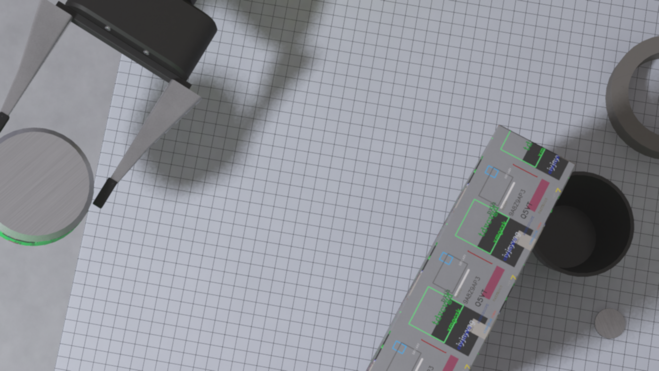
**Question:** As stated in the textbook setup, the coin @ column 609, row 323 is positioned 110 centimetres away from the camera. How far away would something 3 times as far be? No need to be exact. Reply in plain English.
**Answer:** Going by the figure you gave, it's 330 centimetres.

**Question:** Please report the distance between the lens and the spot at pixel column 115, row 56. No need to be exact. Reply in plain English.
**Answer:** The camera is 201 centimetres from the spot at pixel column 115, row 56.

